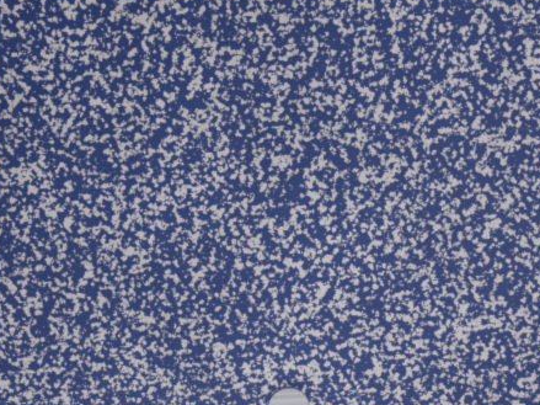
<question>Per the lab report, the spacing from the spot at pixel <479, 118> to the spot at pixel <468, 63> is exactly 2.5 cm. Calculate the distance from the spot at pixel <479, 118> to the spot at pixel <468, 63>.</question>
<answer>2.5 cm</answer>
